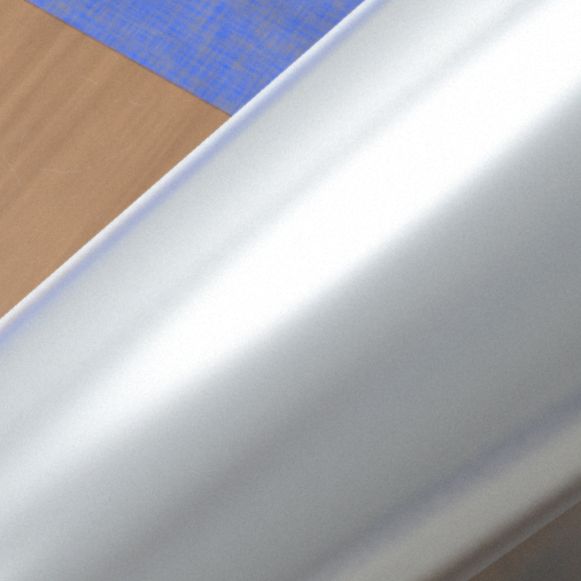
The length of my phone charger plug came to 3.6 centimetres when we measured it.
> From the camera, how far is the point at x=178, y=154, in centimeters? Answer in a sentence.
Measured from the camera, the point at x=178, y=154 is 58 centimetres away.
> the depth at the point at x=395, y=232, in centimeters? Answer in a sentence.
The z-distance from the camera to the point at x=395, y=232 is 15.9 centimetres.
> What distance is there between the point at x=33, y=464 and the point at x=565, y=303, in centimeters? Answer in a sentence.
As the crow flies, the point at x=33, y=464 to the point at x=565, y=303 is 7 centimetres.
